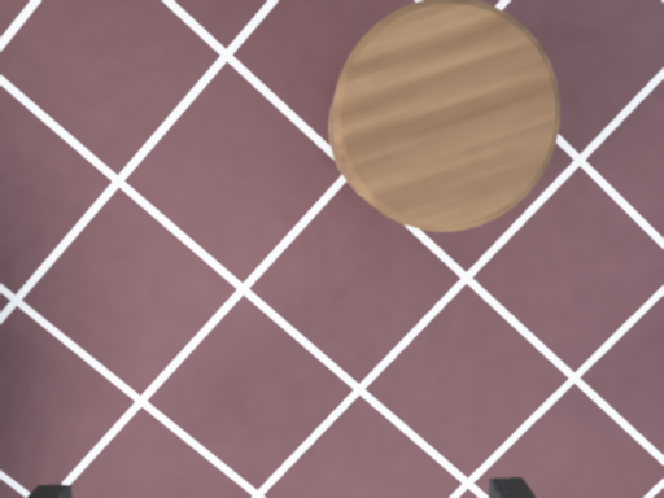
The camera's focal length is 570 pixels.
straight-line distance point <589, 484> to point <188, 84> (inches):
5
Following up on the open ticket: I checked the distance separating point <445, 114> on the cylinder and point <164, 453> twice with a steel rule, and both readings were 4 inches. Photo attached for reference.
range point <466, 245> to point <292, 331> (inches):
2
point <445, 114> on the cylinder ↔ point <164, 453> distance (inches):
4
